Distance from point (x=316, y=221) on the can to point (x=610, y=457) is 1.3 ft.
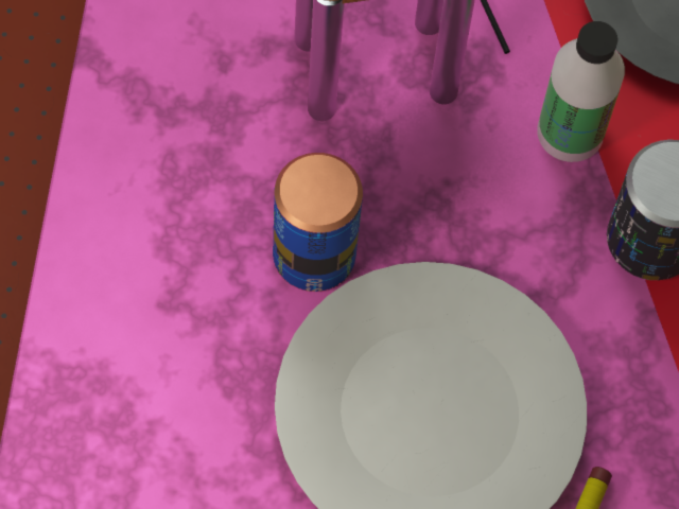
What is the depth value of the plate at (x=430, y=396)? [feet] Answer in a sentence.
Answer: It's 7.6 ft away.
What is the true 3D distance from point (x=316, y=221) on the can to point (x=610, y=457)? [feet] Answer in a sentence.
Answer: The answer is 1.3 ft.
